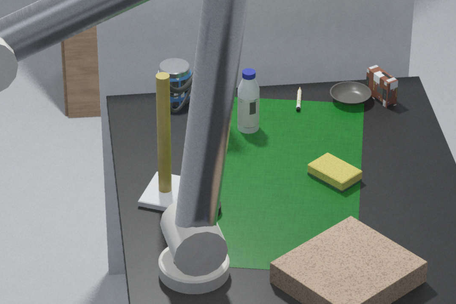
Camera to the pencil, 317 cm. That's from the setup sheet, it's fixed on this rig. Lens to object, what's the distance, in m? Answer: 3.17 m
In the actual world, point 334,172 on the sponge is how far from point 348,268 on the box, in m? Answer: 0.3 m
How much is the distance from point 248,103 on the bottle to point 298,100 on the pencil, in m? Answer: 0.16 m
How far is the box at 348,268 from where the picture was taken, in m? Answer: 2.67 m
